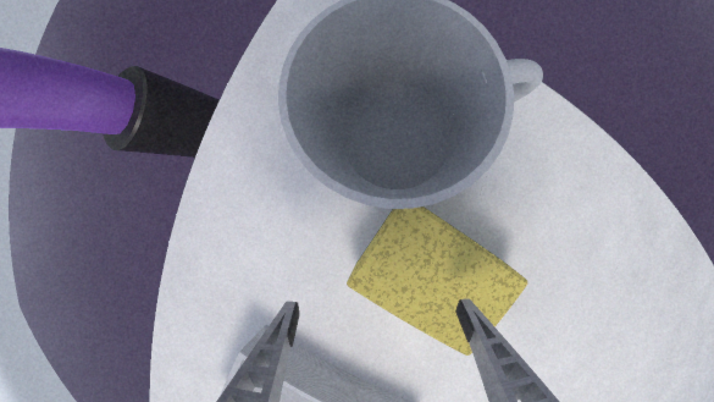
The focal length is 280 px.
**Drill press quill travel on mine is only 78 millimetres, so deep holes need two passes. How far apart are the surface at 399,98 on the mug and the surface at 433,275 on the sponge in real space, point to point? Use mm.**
115 millimetres

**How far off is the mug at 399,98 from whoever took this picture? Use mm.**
175 millimetres

